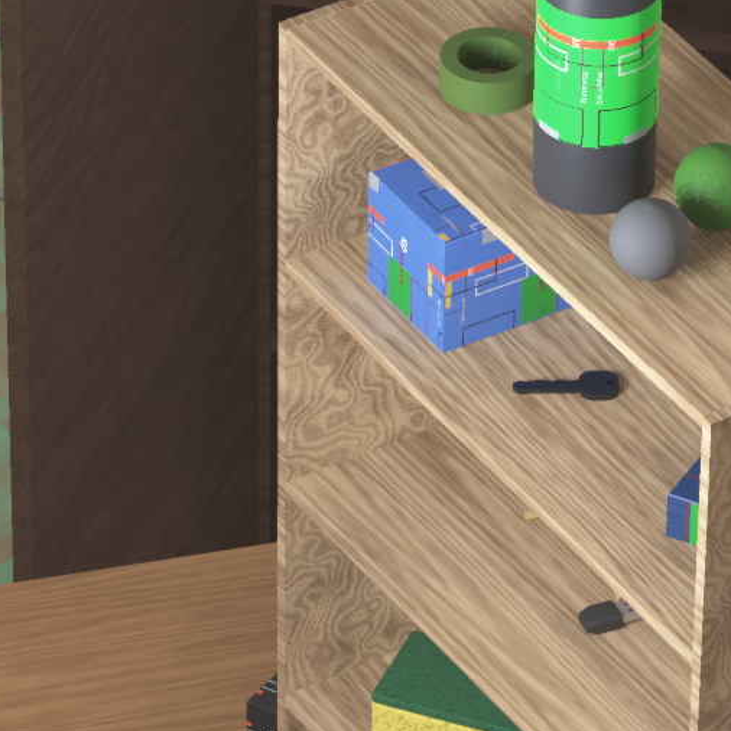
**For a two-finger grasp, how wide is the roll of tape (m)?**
0.05 m

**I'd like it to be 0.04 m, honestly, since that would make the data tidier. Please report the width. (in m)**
0.05 m

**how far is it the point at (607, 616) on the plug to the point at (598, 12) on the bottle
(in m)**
0.4 m

